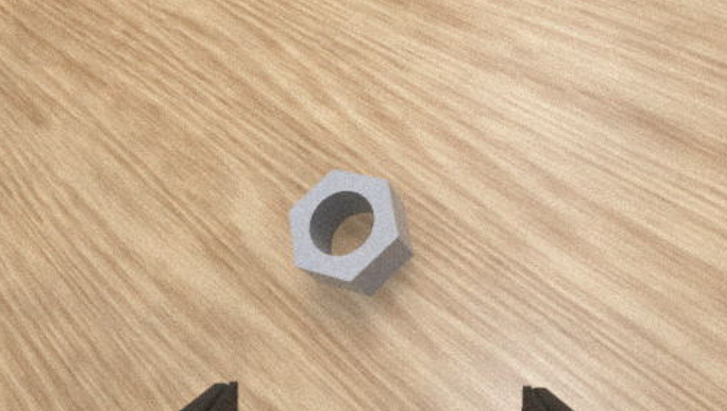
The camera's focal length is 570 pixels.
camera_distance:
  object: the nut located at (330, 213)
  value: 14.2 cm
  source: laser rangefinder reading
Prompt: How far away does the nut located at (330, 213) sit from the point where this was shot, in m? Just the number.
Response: 0.142

